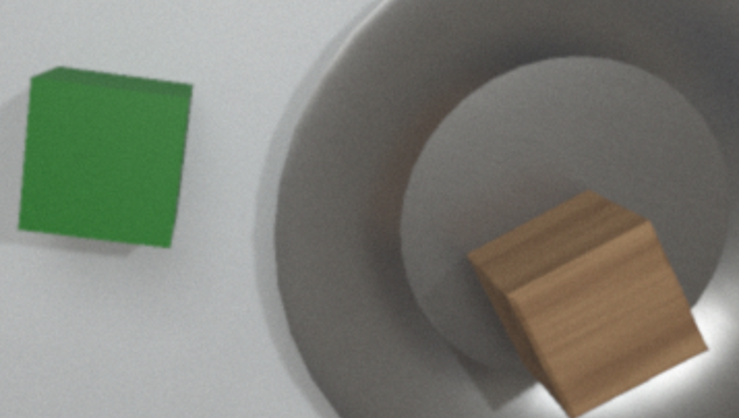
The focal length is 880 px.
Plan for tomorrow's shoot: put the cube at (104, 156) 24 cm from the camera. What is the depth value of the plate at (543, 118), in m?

0.256 metres

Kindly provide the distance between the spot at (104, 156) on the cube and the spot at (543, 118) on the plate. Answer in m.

0.123 metres

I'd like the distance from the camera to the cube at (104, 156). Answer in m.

0.205 metres

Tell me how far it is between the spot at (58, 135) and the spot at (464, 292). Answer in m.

0.126 metres

